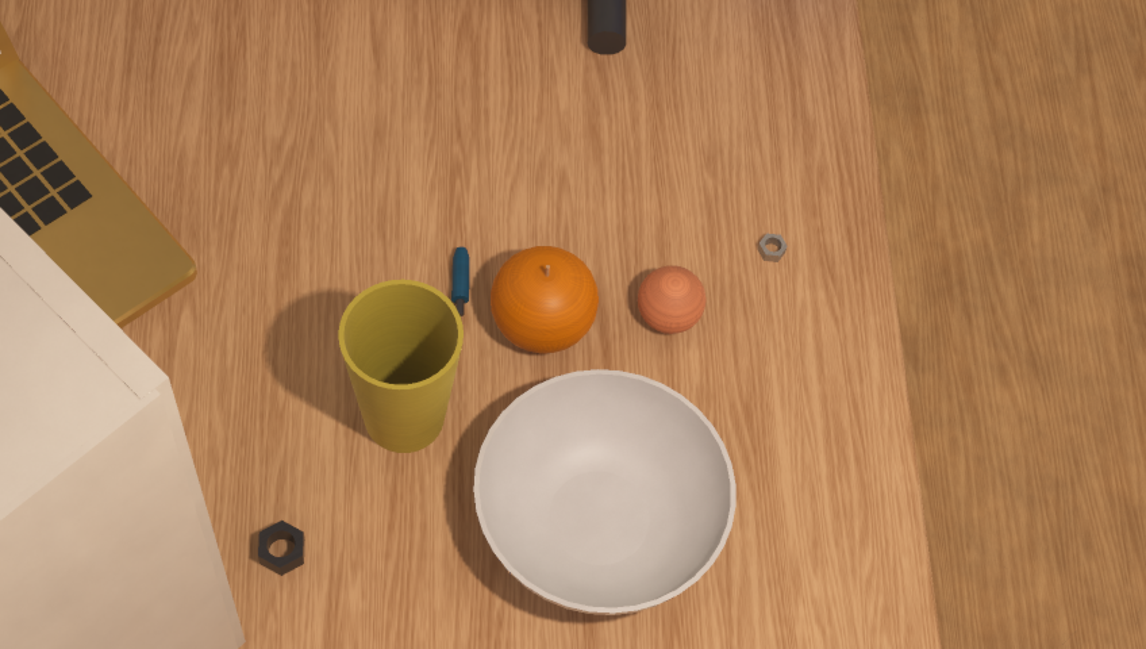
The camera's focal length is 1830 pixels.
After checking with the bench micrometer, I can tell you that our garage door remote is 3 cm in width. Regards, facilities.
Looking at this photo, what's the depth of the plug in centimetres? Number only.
115.8
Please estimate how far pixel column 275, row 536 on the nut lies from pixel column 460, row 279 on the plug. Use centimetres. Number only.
20.3
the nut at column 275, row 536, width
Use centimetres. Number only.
2.6
